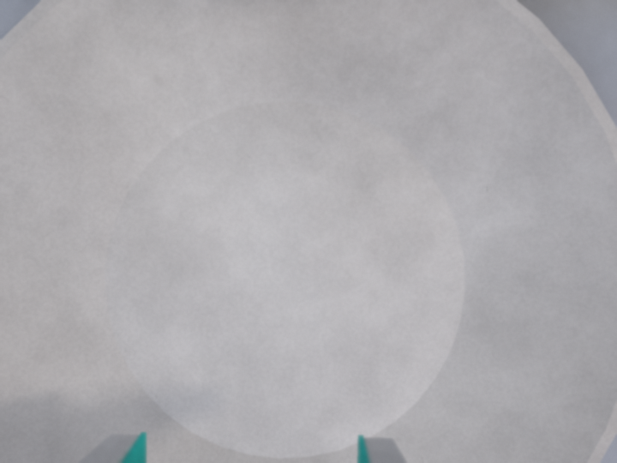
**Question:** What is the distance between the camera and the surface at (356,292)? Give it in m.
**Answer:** 0.147

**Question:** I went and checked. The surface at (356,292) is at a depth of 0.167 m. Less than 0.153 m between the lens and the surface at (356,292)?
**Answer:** no

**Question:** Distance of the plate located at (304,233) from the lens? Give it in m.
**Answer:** 0.165

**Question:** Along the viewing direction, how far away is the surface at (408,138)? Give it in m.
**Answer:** 0.163

